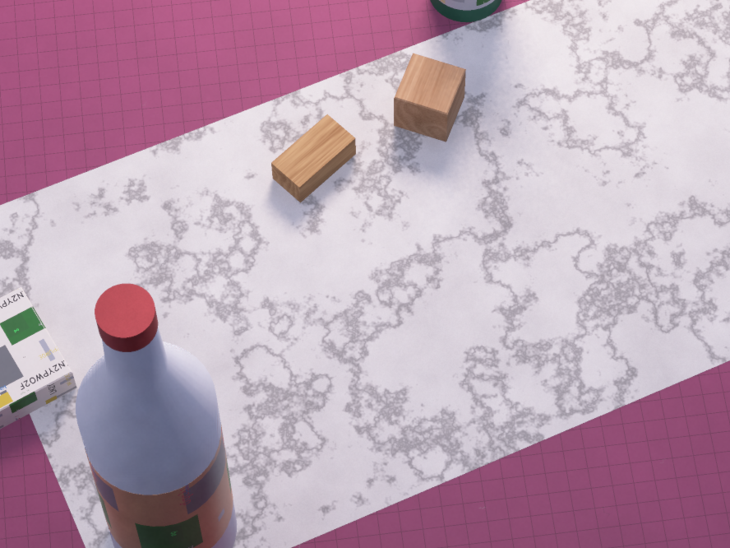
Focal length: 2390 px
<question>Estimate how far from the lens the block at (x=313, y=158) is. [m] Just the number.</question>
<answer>1.55</answer>
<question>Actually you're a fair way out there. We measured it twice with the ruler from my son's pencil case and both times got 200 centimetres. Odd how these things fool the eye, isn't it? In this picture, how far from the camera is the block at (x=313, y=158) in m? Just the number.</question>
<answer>2</answer>
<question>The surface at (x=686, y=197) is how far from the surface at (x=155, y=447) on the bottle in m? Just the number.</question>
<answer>0.59</answer>
